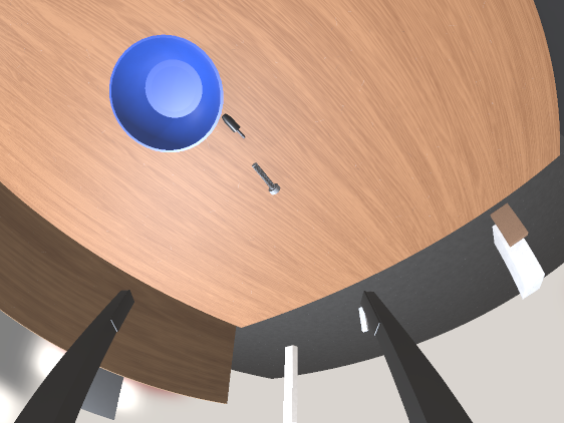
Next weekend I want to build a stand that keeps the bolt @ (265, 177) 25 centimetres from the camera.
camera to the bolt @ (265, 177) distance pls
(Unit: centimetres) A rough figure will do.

32 centimetres

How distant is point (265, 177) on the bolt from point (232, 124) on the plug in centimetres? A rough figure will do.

8 centimetres

